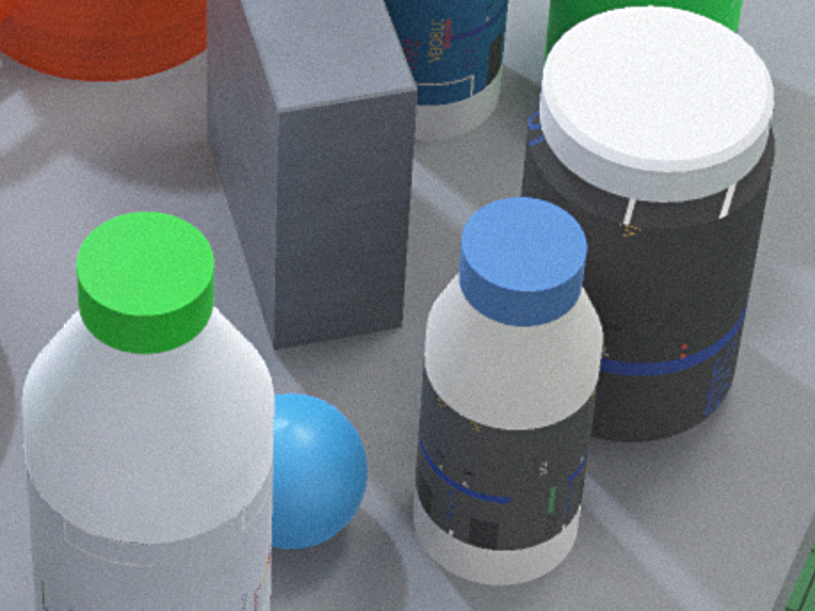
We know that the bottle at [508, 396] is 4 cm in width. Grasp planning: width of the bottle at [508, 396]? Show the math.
Real size ≈ 4.0 cm (your figure)
No estimate is needed, so the answer is 4.0 cm.
